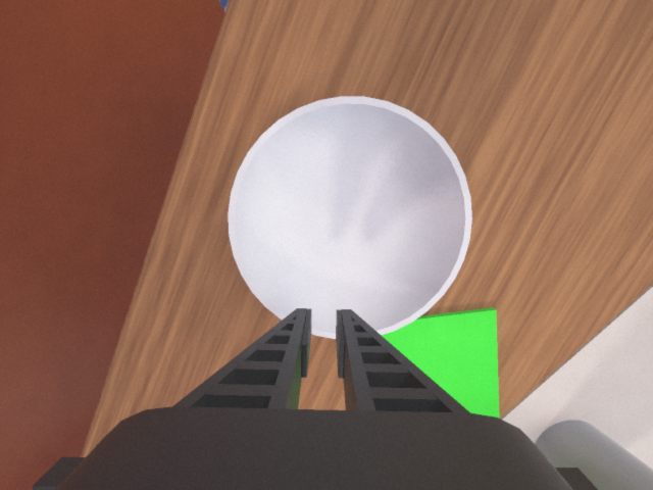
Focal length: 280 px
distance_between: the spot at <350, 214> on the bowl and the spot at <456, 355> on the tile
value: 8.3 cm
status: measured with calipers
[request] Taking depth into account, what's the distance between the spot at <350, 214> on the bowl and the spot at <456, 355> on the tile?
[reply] 8.3 cm.
